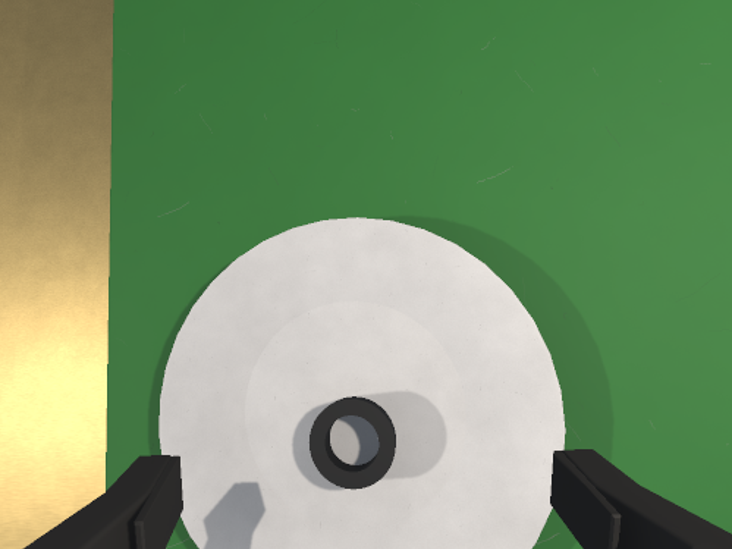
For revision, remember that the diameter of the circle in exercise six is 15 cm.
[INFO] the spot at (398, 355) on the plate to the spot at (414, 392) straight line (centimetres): 2.5
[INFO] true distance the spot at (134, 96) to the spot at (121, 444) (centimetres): 25.6
